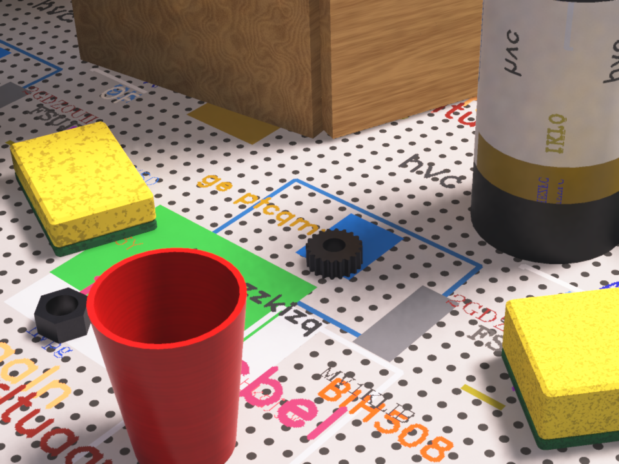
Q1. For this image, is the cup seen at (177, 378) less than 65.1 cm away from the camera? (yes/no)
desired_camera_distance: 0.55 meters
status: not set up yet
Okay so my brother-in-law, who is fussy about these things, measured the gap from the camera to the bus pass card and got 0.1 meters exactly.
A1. yes

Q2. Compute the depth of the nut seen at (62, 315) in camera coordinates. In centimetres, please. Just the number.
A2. 62.5

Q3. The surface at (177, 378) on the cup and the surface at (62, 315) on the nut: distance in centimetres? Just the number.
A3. 14.1

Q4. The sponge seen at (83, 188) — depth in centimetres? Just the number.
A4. 69.7

